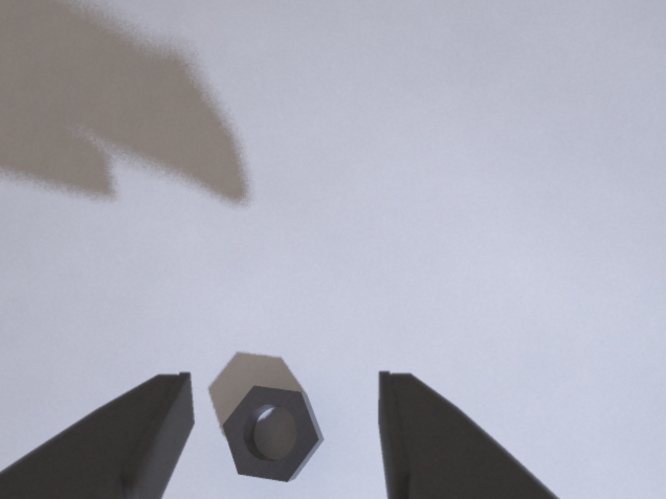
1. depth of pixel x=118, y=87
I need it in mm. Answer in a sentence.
Pixel x=118, y=87 sits 231 millimetres from the camera.
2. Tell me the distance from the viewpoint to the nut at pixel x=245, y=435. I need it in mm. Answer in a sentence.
The depth of the nut at pixel x=245, y=435 is 172 millimetres.
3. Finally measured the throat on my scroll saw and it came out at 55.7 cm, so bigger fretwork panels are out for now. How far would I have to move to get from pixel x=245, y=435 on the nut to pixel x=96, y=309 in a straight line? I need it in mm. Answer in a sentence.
As the crow flies, pixel x=245, y=435 on the nut to pixel x=96, y=309 is 73 millimetres.
